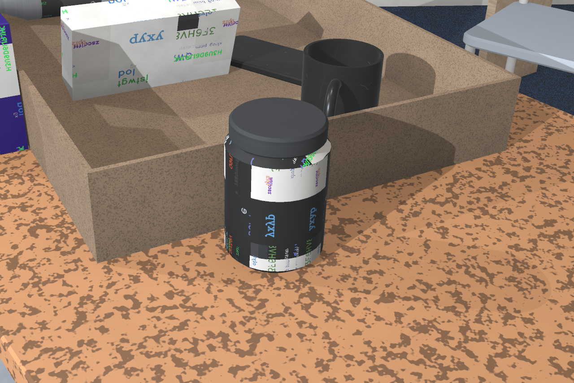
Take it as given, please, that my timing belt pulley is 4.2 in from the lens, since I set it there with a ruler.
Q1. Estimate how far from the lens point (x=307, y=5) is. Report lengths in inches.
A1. 38.2

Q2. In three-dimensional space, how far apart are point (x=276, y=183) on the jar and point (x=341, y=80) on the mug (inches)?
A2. 7.8

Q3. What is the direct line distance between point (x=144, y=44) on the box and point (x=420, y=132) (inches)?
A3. 11.7

